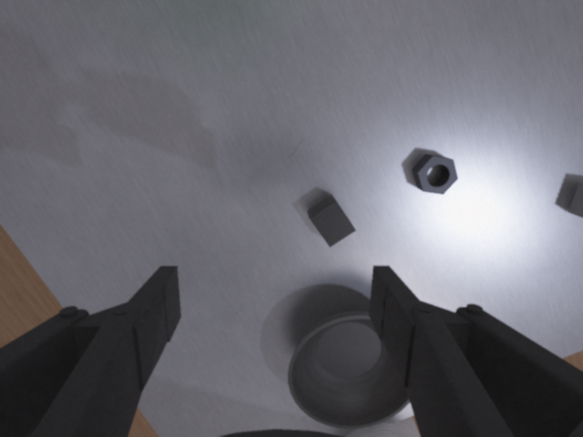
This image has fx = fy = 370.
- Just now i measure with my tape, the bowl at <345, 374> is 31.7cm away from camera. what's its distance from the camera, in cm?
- Seen from the camera, the bowl at <345, 374> lies at a depth of 31.7cm.
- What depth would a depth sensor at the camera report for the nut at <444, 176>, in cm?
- The distance from the camera to the nut at <444, 176> is 26.6cm.
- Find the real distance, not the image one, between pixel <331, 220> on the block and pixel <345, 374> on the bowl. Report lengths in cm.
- A straight line from pixel <331, 220> on the block to pixel <345, 374> on the bowl would be 14.6cm long.
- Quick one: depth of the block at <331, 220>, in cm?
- The block at <331, 220> sits 26cm from the camera.
